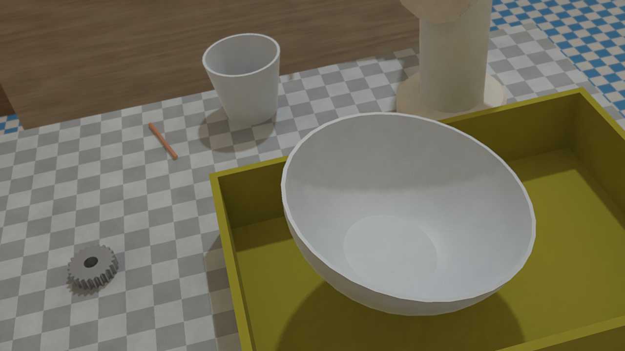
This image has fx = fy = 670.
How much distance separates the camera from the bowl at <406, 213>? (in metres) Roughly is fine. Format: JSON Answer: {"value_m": 0.6}
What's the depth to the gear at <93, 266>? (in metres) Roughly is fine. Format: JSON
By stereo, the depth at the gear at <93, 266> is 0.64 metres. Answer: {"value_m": 0.64}
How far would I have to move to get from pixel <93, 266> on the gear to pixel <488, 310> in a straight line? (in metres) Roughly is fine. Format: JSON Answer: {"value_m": 0.36}
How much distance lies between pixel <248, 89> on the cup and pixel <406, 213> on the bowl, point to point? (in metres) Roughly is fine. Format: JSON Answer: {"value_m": 0.26}
